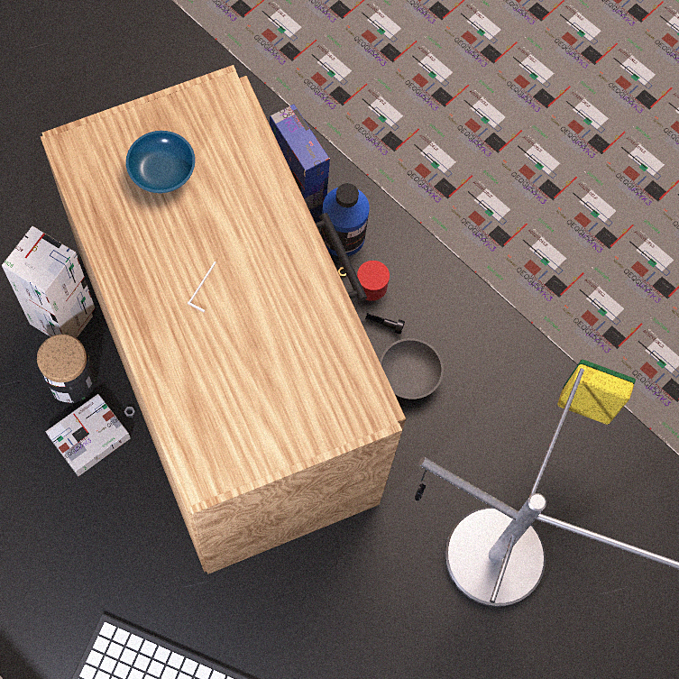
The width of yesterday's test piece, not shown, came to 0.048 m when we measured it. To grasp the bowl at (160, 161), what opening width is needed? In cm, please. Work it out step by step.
Depth: about 153.7 cm
Opposite edges: (125, 161), (194, 161)
Apparent span = 194 - 125 = 69 px
Focal length: about 1330 px
Physical span = depth * apparent span / focal length = 153.7 * 69 / 1330 = 8.0 cm
